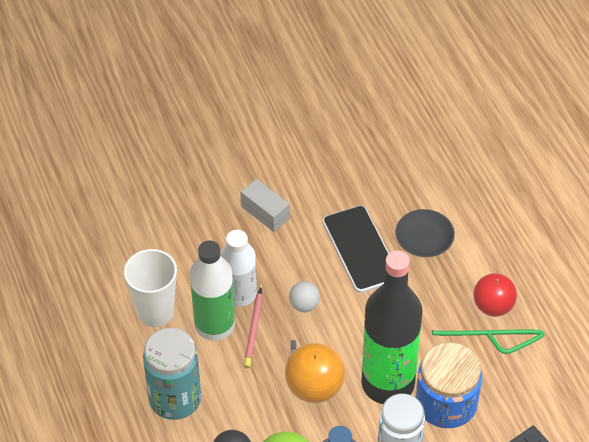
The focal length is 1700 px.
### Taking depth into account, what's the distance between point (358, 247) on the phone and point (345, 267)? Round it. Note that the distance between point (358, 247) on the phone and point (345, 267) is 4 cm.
4 cm.

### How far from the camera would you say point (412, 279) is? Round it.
250 cm.

